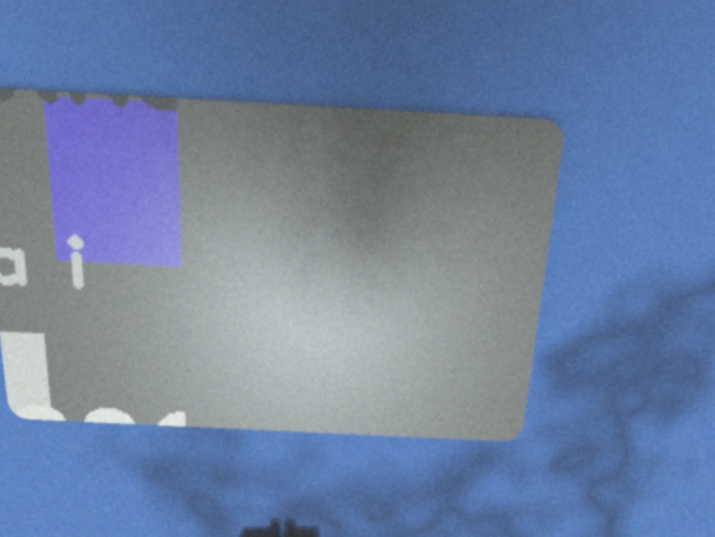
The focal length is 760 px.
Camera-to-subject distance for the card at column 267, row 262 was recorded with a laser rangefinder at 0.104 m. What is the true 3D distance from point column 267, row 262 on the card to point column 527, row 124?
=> I get 0.039 m.
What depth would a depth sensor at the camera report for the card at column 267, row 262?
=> Depth: 0.104 m.
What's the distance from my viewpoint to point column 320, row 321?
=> The depth is 0.107 m.
